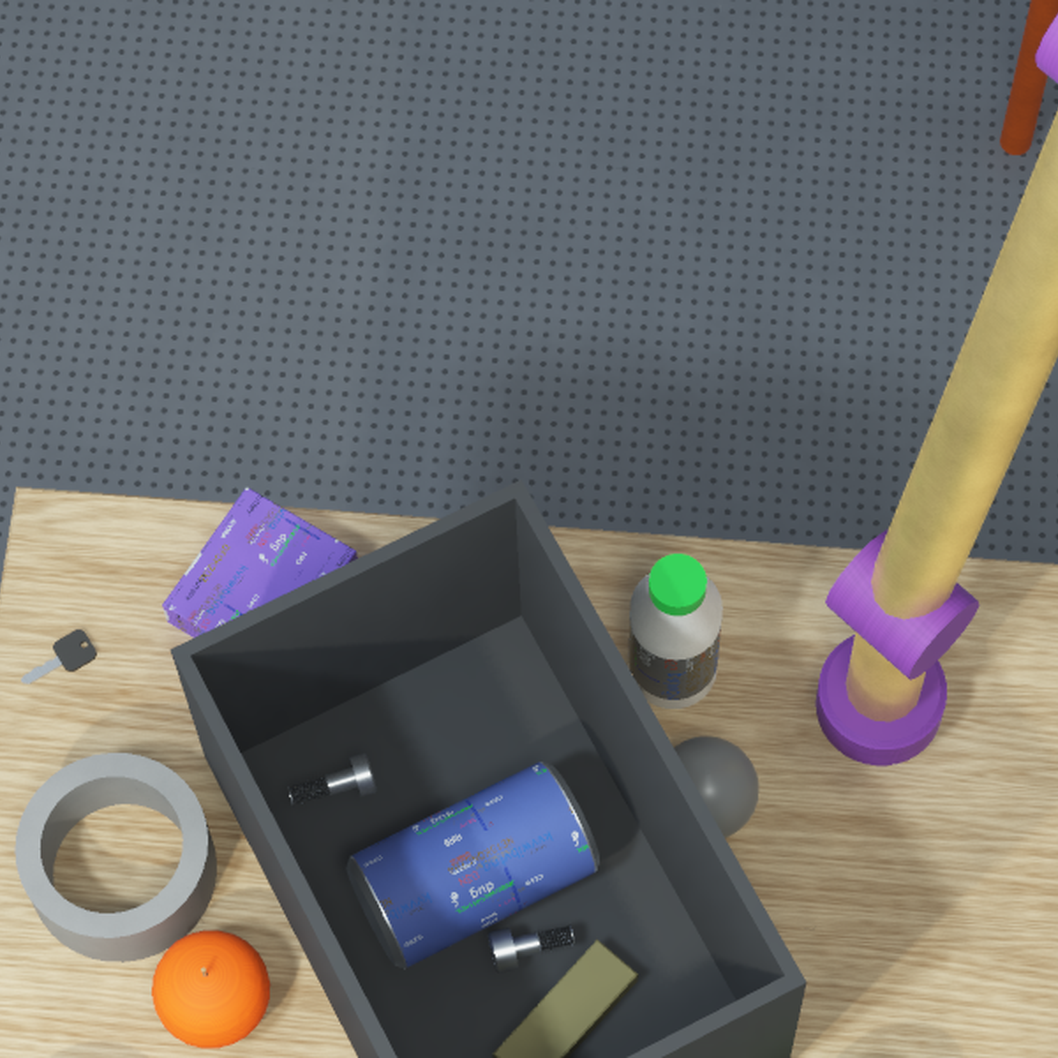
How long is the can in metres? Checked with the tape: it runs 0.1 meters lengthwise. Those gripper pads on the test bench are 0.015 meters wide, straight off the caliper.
0.1 meters.
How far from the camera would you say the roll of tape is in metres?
About 1.49 meters.
